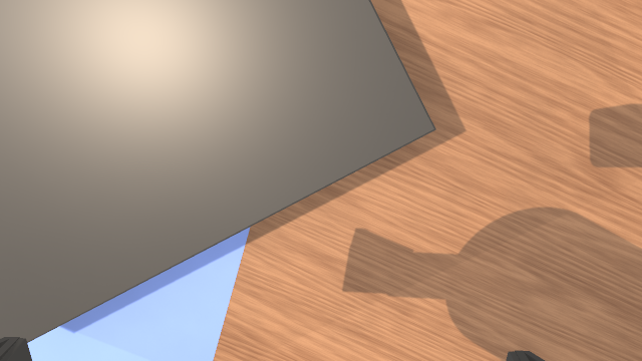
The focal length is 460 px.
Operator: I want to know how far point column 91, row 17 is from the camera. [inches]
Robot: About 7.9 inches.
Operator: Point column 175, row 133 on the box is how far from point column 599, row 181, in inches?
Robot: The distance is about 8.3 inches.
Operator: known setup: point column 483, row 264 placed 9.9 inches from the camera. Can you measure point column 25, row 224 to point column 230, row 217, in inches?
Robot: It comes to 3.9 inches.
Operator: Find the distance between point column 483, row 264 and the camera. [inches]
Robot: The camera is 9.9 inches from point column 483, row 264.
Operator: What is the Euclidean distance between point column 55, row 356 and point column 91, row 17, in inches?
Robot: It comes to 8.2 inches.
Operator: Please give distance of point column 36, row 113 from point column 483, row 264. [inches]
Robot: 9.2 inches
